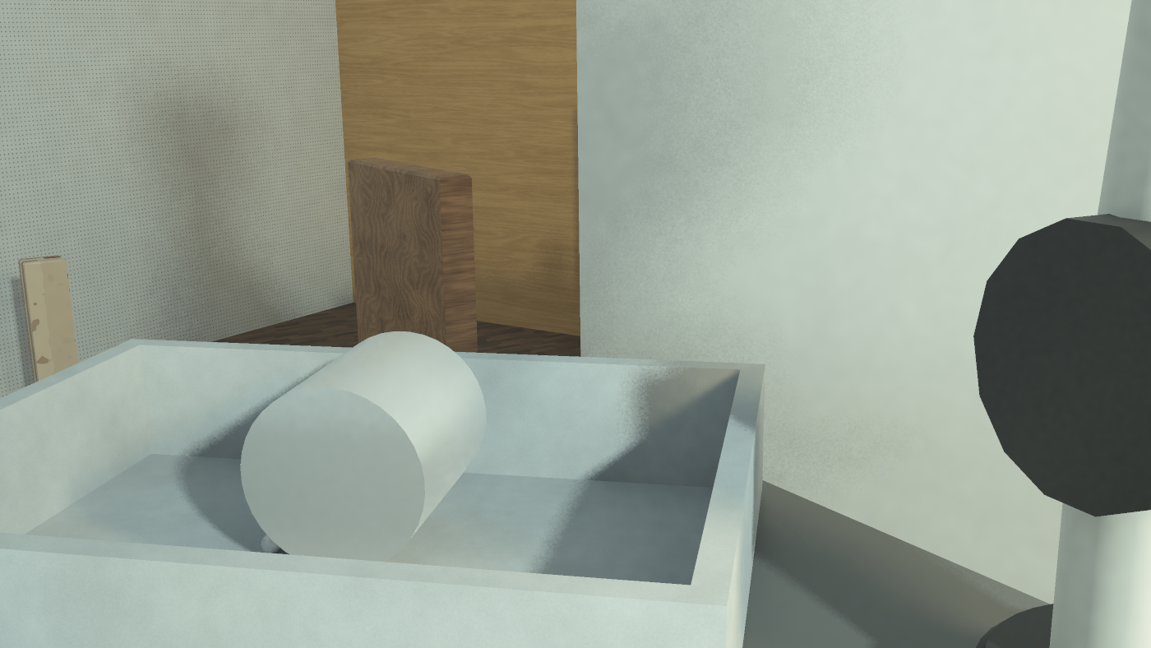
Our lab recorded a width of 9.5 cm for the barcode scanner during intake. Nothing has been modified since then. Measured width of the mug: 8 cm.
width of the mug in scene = 8 cm
